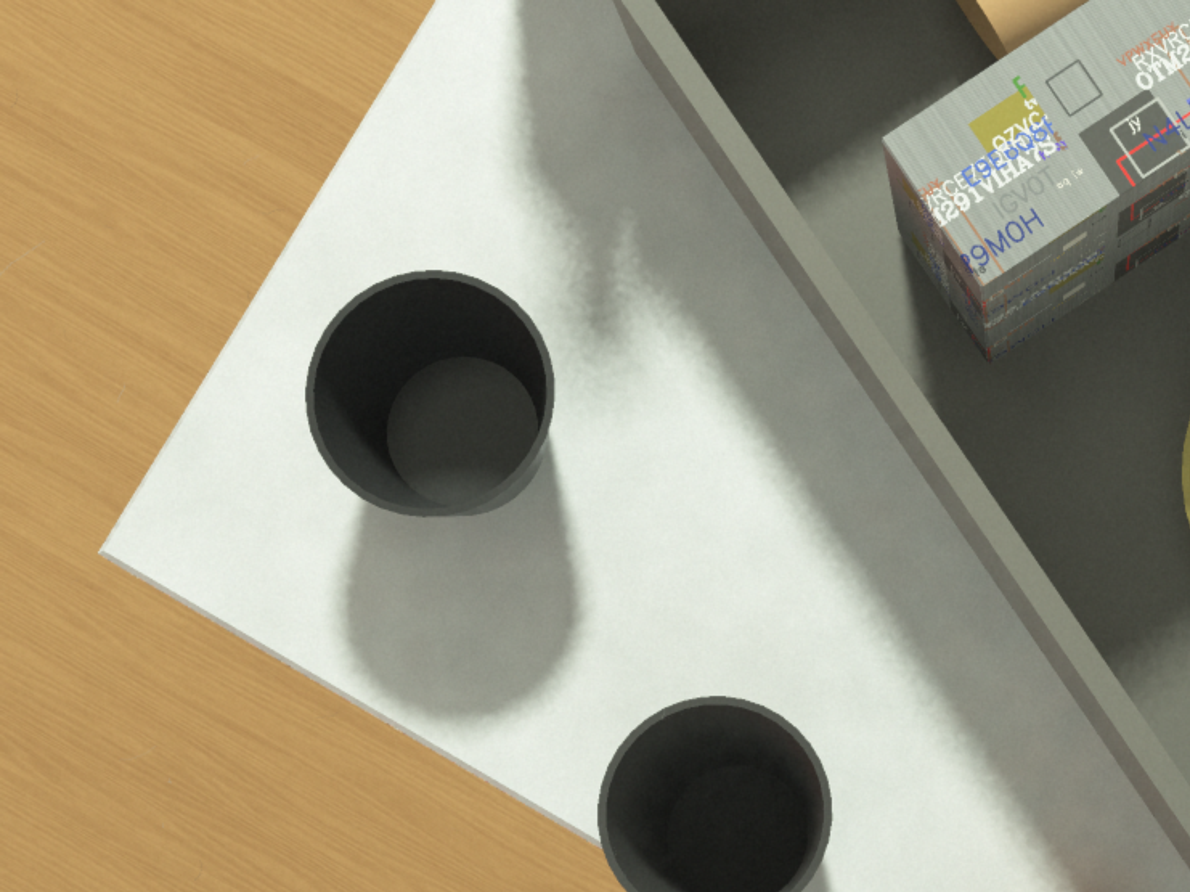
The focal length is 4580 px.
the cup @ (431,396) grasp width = 9 cm
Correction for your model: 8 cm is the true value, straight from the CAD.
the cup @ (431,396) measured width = 8 cm
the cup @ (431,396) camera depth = 152 cm
